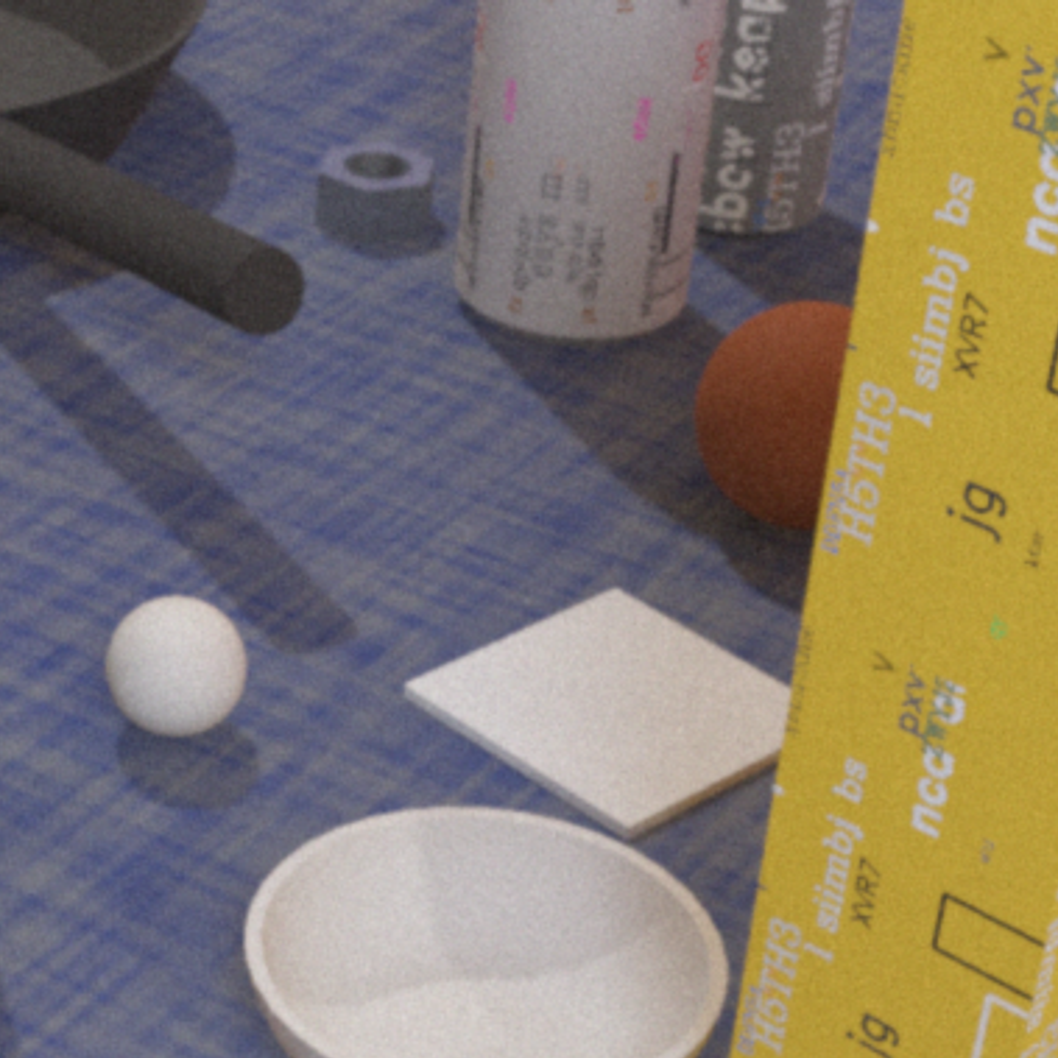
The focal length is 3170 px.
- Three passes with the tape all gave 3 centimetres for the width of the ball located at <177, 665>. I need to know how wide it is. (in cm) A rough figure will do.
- 3 centimetres
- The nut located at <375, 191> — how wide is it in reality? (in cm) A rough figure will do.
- 3 centimetres
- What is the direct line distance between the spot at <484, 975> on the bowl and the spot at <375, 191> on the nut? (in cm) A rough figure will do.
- 35 centimetres
